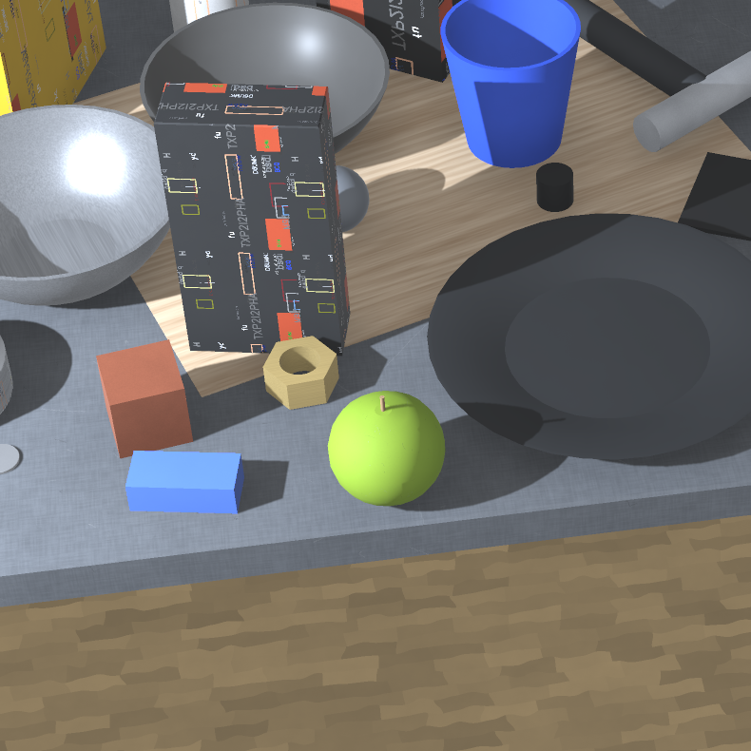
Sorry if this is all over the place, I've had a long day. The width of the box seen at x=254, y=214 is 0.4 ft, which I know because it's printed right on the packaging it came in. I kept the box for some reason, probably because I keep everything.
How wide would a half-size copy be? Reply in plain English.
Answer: That comes to 0.2 ft.
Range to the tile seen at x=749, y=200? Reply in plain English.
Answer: The depth is 6.5 ft.
